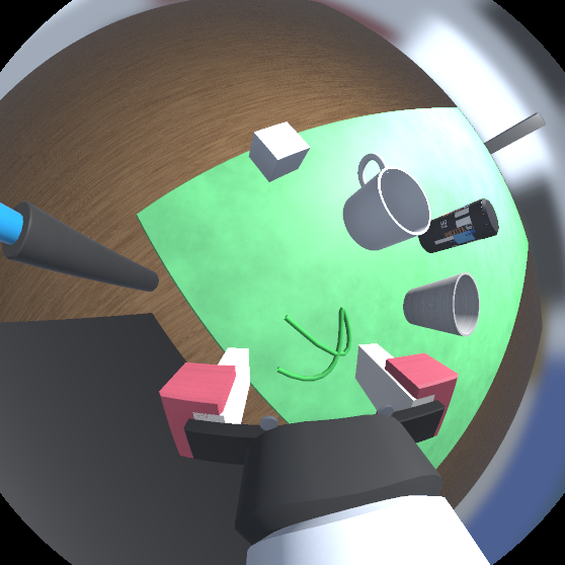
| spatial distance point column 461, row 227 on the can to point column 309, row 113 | 133.1 cm |
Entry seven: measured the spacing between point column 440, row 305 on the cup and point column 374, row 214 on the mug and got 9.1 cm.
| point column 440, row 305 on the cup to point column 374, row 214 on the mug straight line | 9.1 cm |
